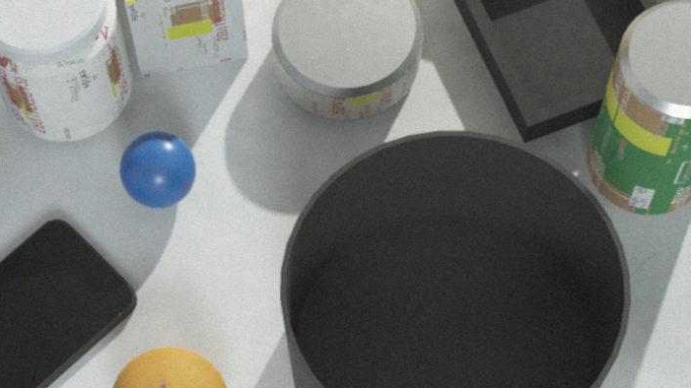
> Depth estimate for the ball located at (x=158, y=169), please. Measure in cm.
I'd say 89.7 cm.
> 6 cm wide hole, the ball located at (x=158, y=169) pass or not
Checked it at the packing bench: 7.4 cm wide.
No.
